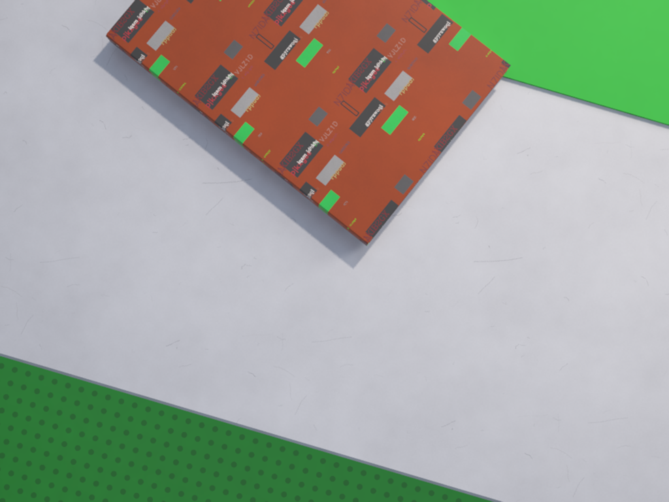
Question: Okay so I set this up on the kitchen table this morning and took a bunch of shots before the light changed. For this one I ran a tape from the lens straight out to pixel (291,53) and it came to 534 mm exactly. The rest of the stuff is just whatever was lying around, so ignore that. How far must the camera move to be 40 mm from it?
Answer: 494 mm

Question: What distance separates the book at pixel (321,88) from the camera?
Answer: 532 mm

